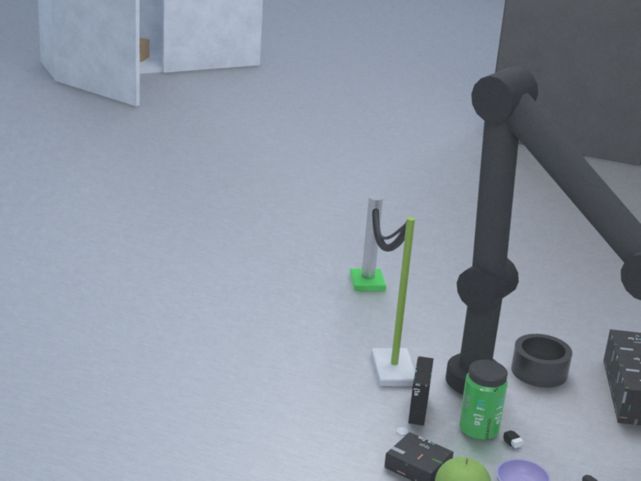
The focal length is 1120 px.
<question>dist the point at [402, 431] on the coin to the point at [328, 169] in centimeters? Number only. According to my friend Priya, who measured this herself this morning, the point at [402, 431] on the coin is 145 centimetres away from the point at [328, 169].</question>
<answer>145</answer>
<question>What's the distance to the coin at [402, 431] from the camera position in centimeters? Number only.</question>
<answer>240</answer>
